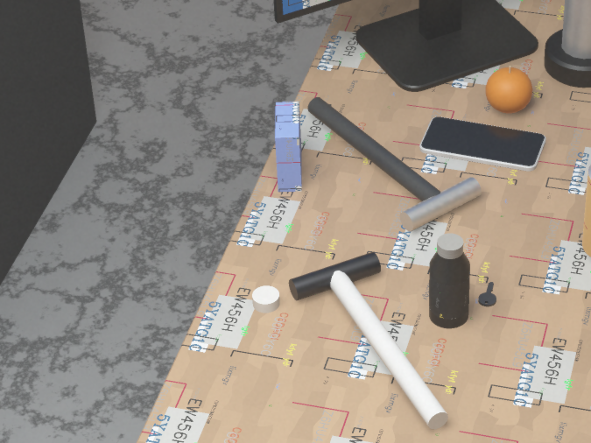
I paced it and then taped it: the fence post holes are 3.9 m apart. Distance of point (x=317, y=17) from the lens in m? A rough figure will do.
4.2 m

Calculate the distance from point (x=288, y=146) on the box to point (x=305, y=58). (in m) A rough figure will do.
1.9 m

